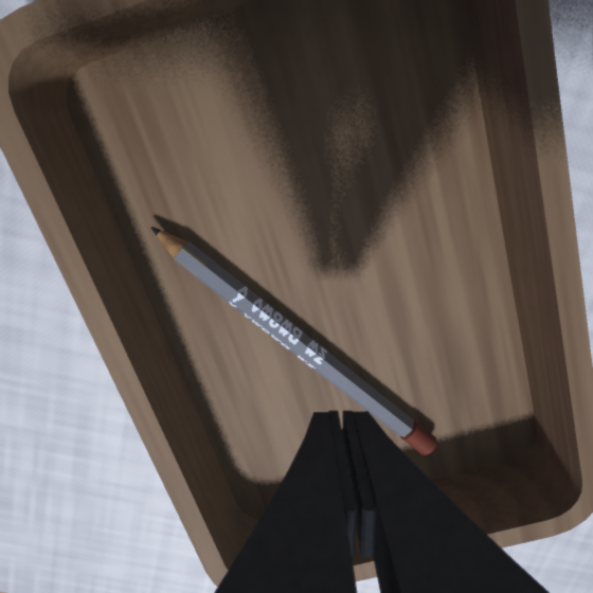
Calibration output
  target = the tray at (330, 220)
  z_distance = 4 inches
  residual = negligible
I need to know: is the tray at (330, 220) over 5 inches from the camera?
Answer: No.
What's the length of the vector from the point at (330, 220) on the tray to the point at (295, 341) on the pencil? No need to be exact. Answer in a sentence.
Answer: A straight line from the point at (330, 220) on the tray to the point at (295, 341) on the pencil would be 1 inch long.
